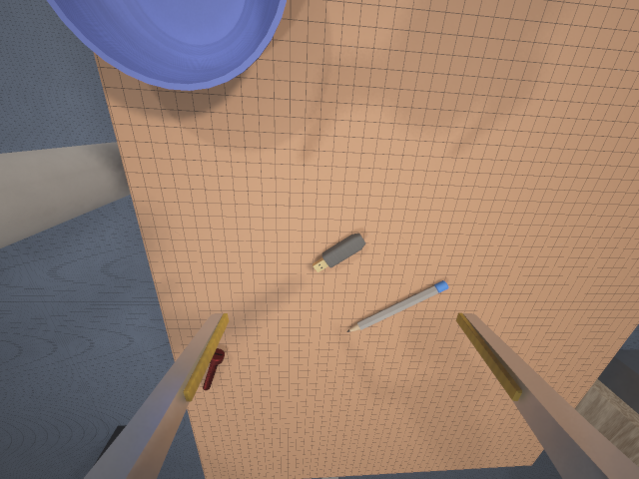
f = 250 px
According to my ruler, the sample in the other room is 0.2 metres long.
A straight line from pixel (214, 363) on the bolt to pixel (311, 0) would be 0.3 metres long.
